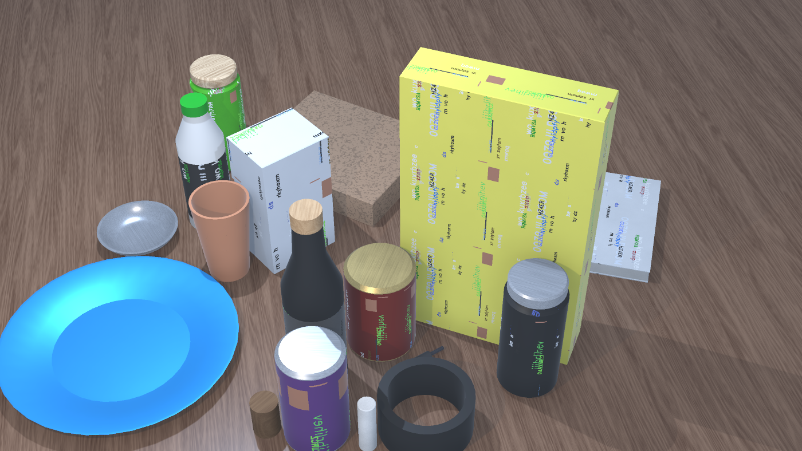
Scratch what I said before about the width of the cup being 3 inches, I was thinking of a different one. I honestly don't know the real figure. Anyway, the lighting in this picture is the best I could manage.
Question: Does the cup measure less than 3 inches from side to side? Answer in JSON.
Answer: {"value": true}

